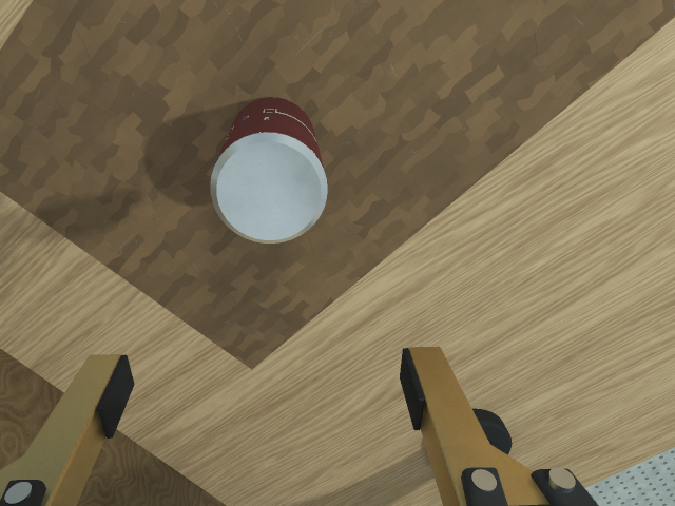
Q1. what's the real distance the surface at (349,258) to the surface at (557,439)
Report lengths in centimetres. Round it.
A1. roughly 35 cm

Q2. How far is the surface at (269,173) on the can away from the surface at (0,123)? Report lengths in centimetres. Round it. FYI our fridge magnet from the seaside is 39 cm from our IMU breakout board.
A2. roughly 24 cm

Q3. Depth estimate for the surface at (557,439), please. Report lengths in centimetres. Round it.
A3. roughly 56 cm

